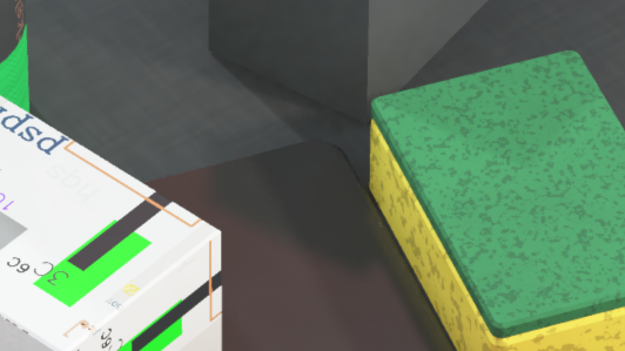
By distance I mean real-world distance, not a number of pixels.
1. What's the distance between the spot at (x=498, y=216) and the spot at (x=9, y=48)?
Around 0.15 m
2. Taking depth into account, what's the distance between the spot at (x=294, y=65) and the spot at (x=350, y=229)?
Around 0.07 m
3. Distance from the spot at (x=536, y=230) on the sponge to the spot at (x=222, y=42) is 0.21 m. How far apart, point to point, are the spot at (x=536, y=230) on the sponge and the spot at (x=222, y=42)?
0.21 m
